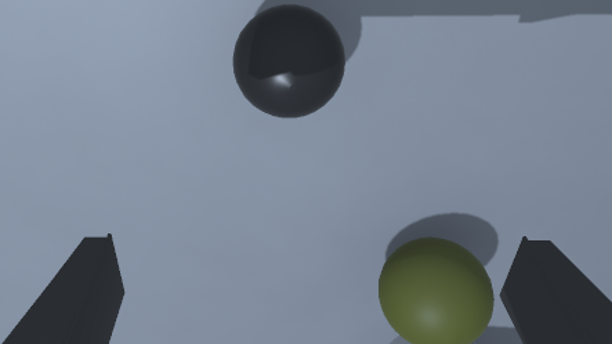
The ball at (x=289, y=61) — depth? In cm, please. 16 centimeters.
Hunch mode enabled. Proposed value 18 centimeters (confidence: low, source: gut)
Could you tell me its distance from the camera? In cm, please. 16 centimeters.
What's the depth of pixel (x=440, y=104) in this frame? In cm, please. 23 centimeters.
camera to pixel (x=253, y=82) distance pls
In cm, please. 17 centimeters.
